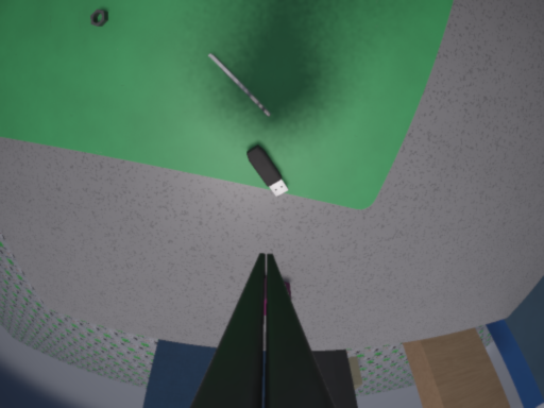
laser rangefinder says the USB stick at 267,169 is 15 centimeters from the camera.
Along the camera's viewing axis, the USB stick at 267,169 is 15 centimeters out.
